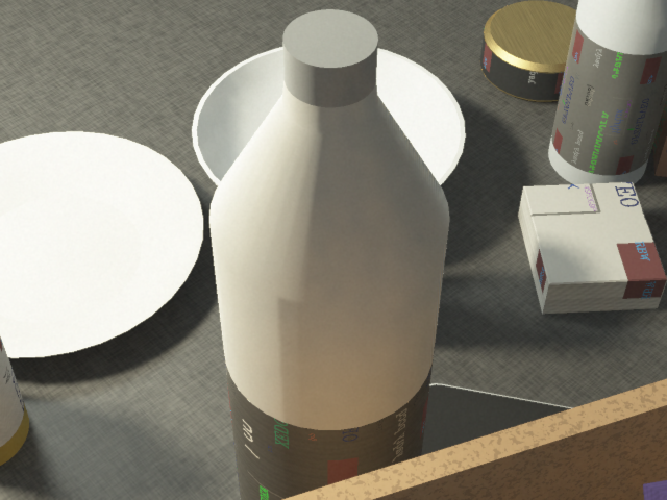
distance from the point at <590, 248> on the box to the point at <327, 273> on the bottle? 338 millimeters
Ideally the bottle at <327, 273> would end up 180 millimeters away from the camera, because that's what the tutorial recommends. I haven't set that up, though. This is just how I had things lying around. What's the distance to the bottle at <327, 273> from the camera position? 371 millimeters
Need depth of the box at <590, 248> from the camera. 670 millimeters
